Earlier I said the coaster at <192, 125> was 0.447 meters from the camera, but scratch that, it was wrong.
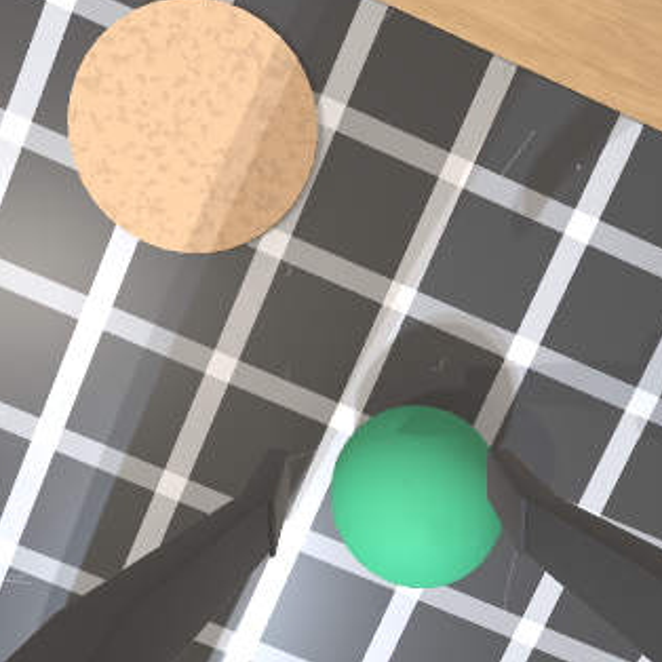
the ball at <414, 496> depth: 0.185 meters
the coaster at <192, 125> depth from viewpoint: 0.229 meters
